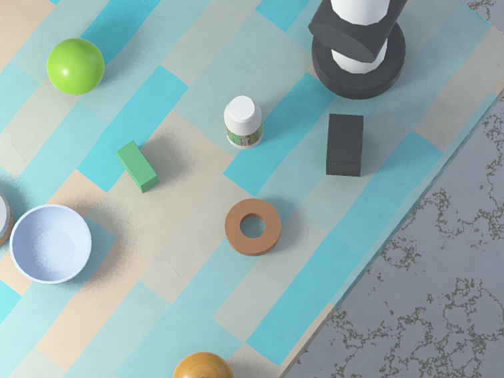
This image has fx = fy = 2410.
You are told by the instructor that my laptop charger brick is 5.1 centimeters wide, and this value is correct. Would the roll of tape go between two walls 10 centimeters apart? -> yep
